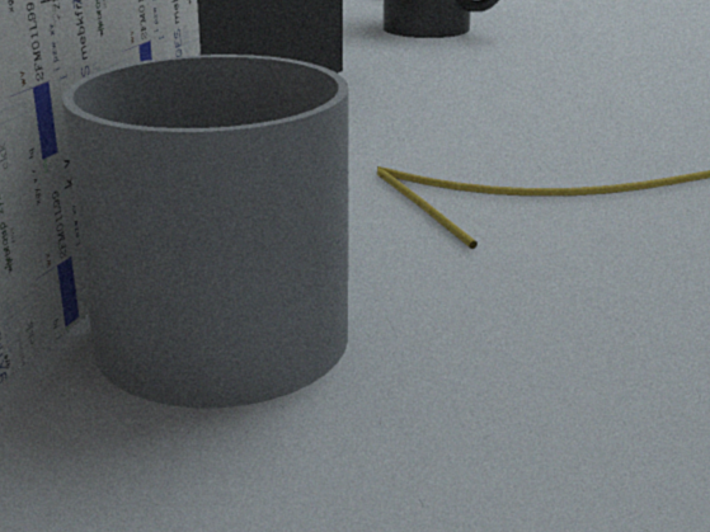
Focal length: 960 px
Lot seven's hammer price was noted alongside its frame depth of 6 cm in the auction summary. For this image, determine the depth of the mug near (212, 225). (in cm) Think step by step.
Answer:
True span ≈ 8.1 cm
Endpoints: (79, 231), (347, 231)
Apparent span = 347 - 79 = 268 px
Distance = focal length * true span / apparent span = 960 * 8.1 / 268 = 29.0 cm
